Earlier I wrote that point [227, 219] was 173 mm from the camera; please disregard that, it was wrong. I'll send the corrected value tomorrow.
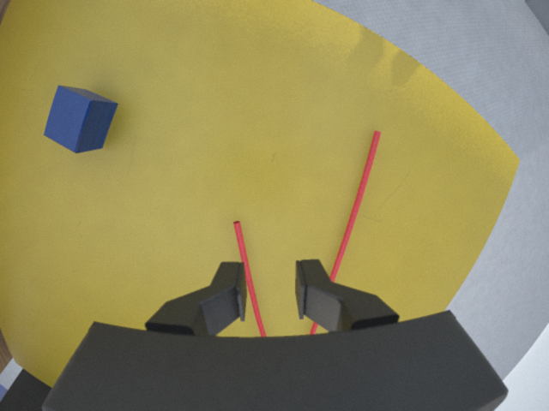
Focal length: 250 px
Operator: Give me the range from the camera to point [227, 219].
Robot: Roughly 201 mm.
